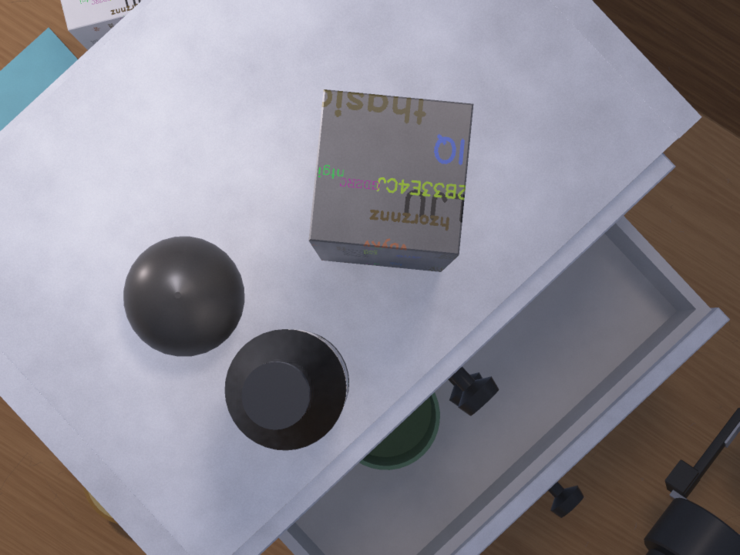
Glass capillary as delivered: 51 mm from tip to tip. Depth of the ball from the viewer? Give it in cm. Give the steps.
True span ≈ 6.5 cm
Endpoints: (129, 323), (237, 269)
Apparent span = √((237 − 129)² + (323 − 269)²) = 121 px
Focal length ≈ 1830 px
Distance from the camera = focal length × true span ÷ apparent span = 1830 × 6.5 ÷ 121 = 98.3 cm
